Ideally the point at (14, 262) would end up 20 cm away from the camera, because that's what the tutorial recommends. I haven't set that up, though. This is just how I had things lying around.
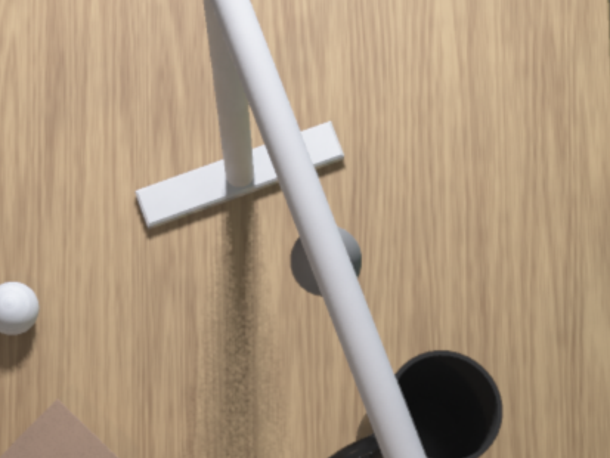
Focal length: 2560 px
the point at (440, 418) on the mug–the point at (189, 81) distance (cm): 51
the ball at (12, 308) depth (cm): 191
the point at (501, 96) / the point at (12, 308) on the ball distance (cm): 41
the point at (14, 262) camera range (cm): 196
